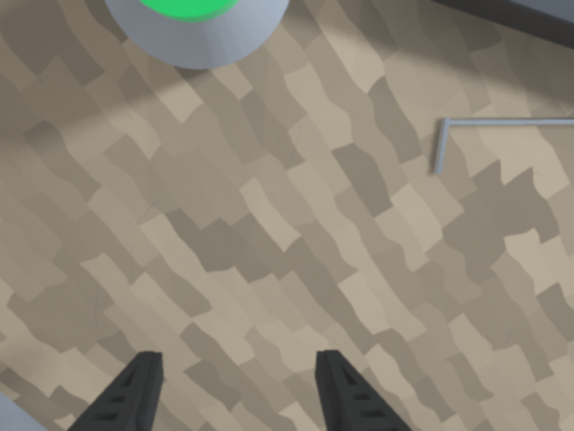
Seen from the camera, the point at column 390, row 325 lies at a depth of 24 centimeters.
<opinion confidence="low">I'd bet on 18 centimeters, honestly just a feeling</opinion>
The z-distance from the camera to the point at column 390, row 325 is 24 centimeters.
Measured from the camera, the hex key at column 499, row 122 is 20 centimeters away.
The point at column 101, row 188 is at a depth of 20 centimeters.
